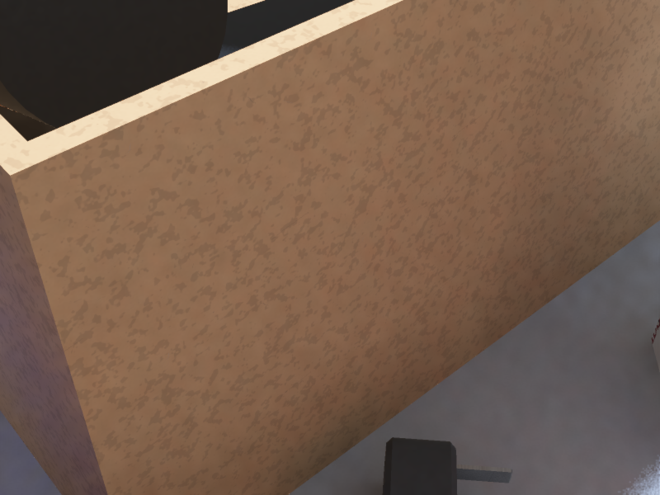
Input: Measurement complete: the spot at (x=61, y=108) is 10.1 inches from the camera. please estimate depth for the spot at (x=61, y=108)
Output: 10.1 inches
